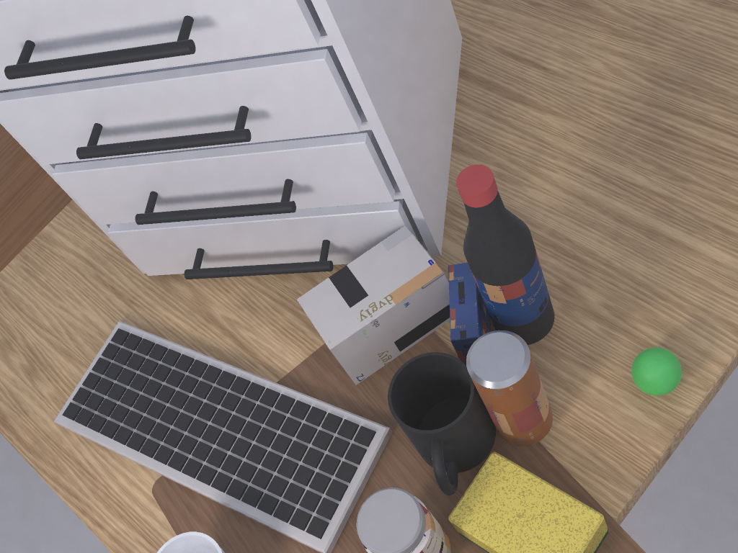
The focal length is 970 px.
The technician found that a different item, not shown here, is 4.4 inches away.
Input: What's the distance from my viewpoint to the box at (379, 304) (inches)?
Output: 35.8 inches
